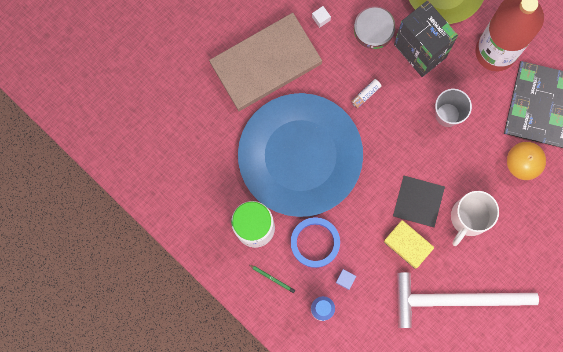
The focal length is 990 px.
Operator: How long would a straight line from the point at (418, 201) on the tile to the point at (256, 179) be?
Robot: approx. 1.1 ft
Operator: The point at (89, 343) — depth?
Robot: approx. 9.5 ft
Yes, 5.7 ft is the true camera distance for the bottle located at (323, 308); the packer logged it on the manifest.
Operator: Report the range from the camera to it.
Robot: 5.7 ft
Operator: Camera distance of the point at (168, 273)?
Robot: approx. 8.8 ft
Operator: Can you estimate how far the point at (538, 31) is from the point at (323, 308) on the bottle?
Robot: approx. 2 ft
